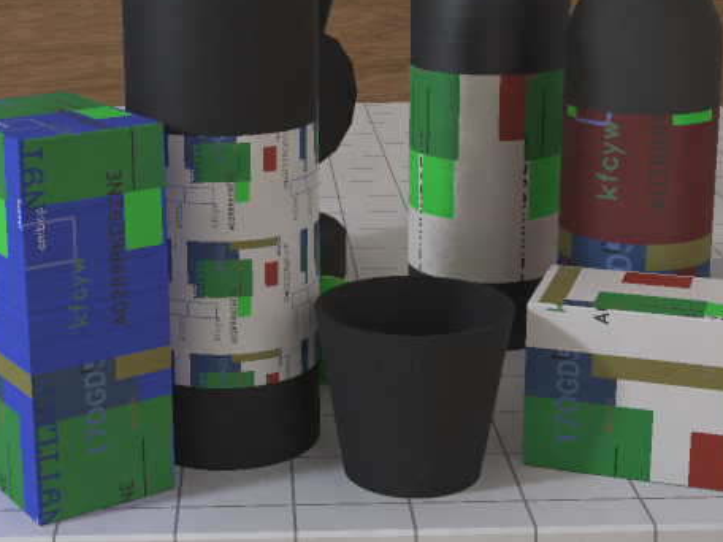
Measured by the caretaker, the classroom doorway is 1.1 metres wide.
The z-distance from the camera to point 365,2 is 3.687 metres.
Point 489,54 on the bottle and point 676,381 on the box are 0.219 metres apart.
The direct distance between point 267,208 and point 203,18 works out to 0.088 metres.
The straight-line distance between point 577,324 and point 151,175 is 0.198 metres.
